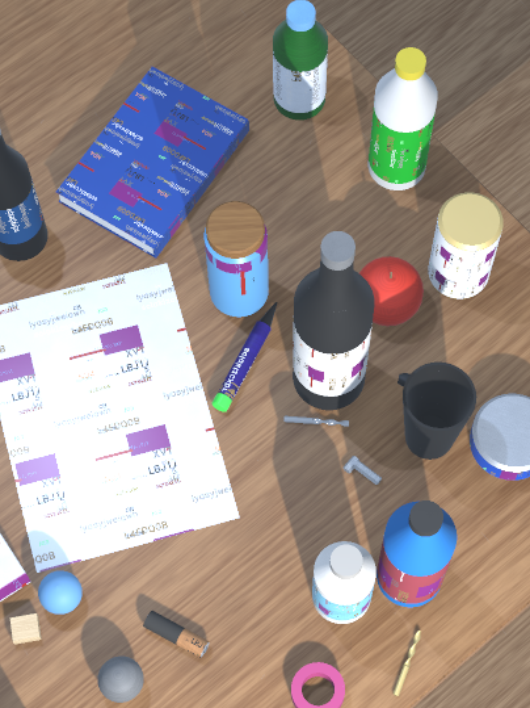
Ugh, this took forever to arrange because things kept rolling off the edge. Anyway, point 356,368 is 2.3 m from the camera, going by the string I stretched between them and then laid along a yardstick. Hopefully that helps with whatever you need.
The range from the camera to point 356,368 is 2.3 m.
